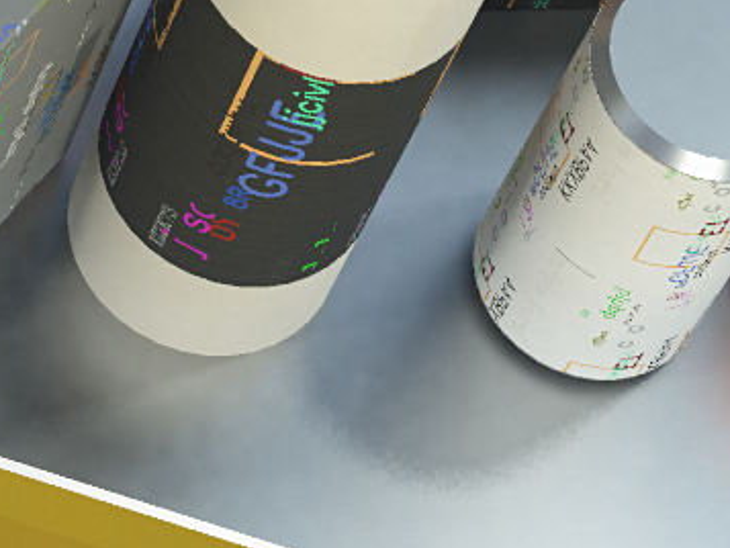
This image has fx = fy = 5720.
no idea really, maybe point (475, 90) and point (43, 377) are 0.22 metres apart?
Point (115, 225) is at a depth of 1.52 metres.
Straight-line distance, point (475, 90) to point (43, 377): 0.16 metres.
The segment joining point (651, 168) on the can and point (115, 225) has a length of 0.15 metres.
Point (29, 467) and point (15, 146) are 0.09 metres apart.
